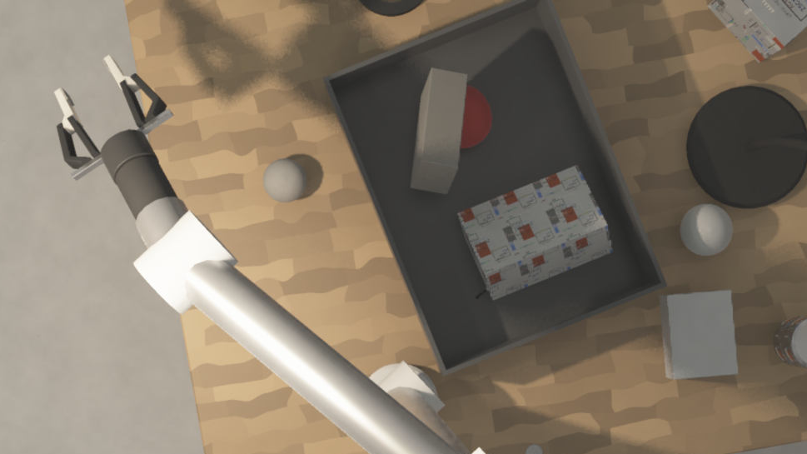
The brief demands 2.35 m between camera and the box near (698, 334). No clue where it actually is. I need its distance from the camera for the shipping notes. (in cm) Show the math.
Physical size: about 8.9 cm
Edges: (663, 337), (734, 331)
Size in the image = sqrt((734 - 663)^2 + (337 - 331)^2) = 71 px
Focal length: about 2010 px
Distance = focal length * physical size / size in the image = 2010 * 8.9 / 71 = 252.0 cm
